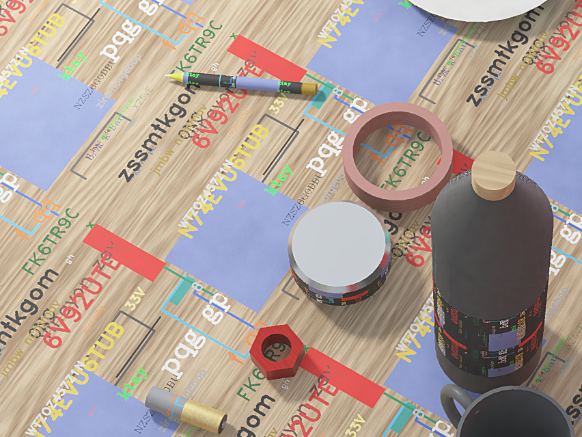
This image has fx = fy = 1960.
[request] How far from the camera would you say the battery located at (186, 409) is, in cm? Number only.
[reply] 157
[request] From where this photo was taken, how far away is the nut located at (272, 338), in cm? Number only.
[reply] 160
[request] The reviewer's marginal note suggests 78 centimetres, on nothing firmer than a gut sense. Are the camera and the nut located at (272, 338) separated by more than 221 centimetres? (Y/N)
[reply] N
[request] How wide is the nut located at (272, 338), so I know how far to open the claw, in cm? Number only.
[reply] 4
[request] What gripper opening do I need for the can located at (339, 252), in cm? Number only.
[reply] 8
